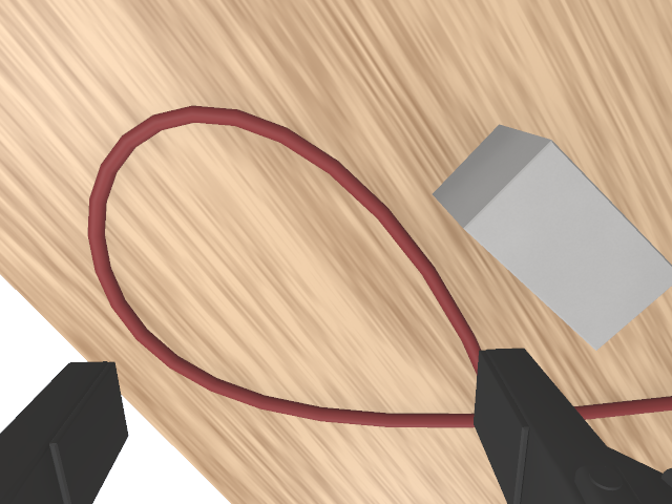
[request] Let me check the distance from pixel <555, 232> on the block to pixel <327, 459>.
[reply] 17 centimetres
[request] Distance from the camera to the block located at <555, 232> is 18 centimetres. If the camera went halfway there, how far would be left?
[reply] 9 centimetres
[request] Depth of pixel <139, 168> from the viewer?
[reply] 22.2 centimetres
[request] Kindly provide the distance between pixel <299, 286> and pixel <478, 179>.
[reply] 9.4 centimetres
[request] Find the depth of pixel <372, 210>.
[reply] 22.5 centimetres
